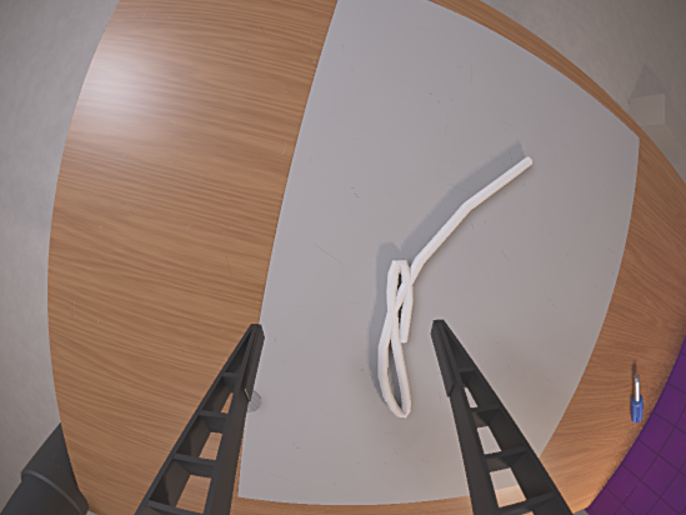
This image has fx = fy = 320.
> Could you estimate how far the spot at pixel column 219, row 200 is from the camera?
18.3 cm.
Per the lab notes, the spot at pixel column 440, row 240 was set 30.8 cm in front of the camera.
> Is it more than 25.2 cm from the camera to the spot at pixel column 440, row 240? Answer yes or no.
Yes.
